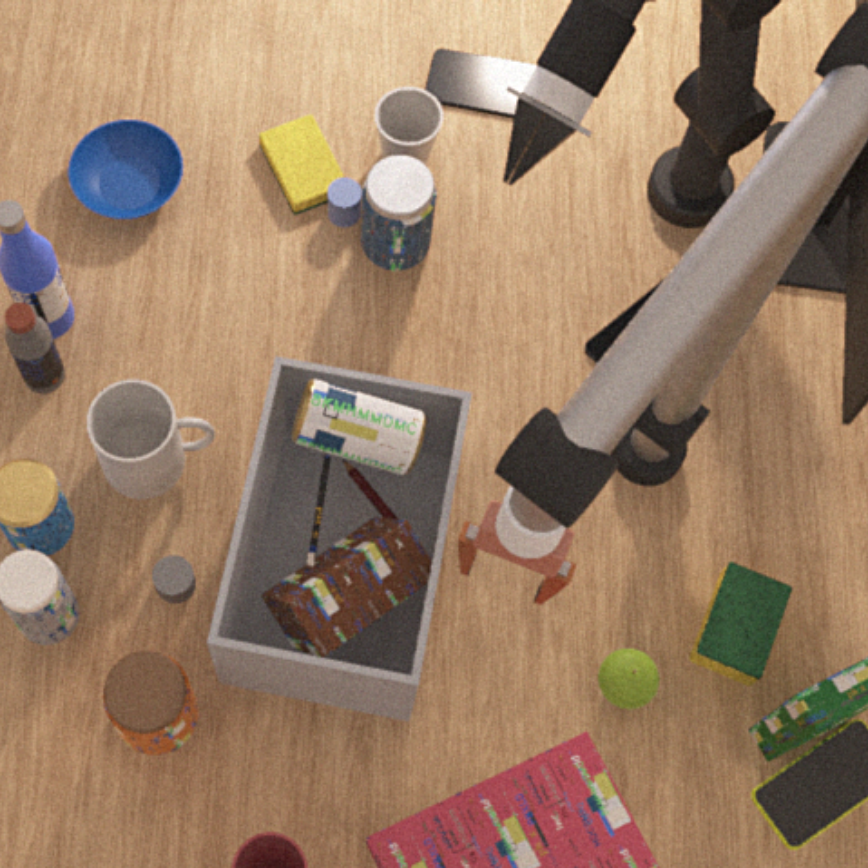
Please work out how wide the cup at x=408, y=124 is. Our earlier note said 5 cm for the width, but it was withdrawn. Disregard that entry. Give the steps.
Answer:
Depth ≈ 175.2 cm
Opposite edges: (376, 120), (439, 128)
Size in pixels = √((439 − 376)² + (128 − 120)²) = 64 px
Focal length ≈ 1500 px
True size = depth × size in pixels / focal length = 175.2 × 64 / 1500 = 7.5 cm
